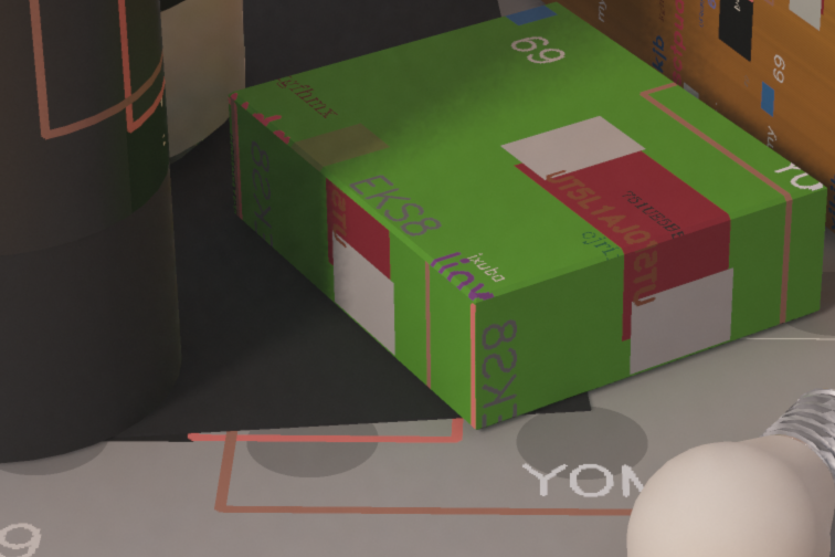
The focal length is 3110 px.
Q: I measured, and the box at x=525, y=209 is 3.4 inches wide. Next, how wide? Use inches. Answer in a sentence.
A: The width across the box at x=525, y=209 works out to 3.4 inches.
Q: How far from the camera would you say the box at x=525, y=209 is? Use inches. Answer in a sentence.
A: The range from the camera to the box at x=525, y=209 is 21 inches.
